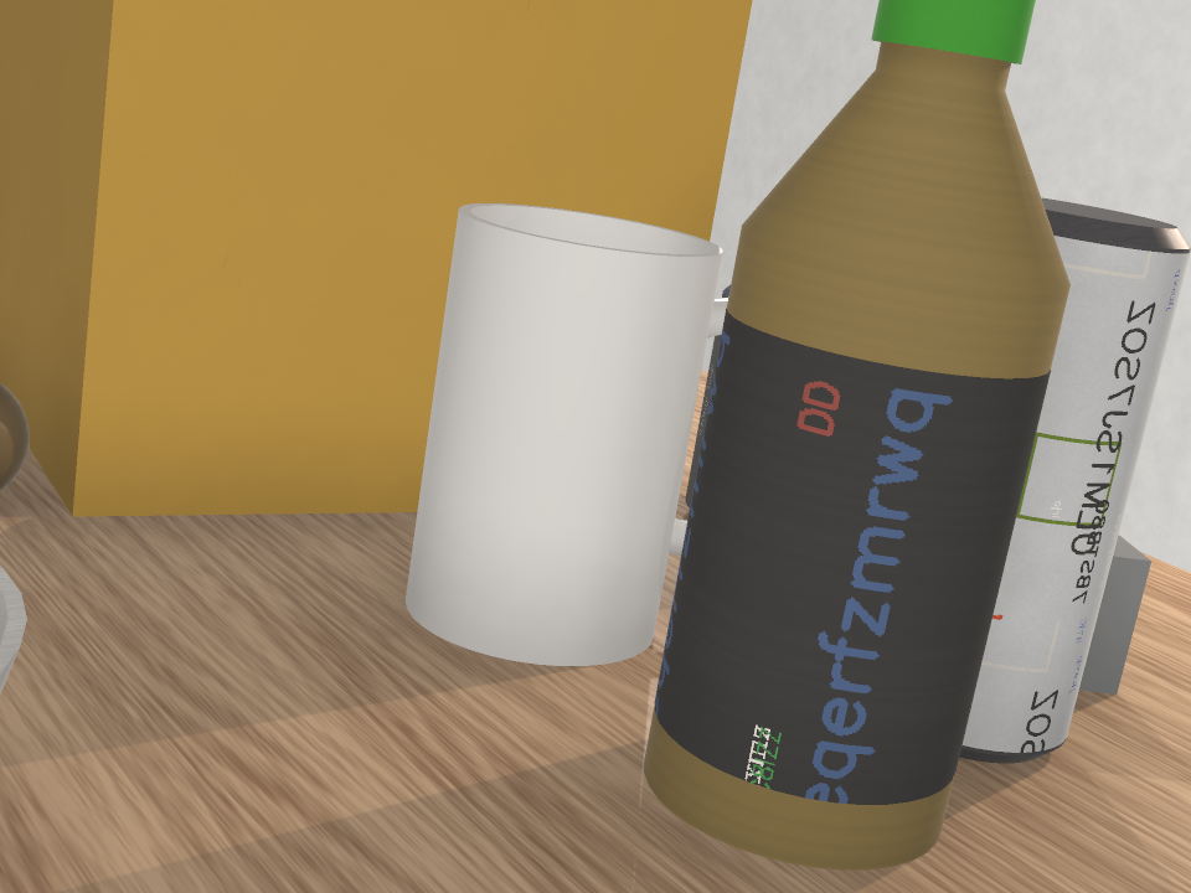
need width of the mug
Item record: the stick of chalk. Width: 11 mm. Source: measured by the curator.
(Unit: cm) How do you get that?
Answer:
Distance ~ 41.4 cm
Edges: (431, 420), (685, 455)
Size in the image = sqrt((685 - 431)**2 + (455 - 420)**2) = 256 px
Focal length ~ 1600 px
Actual size = distance * size in the image / focal length = 41.4 * 256 / 1600 = 6.6 cm
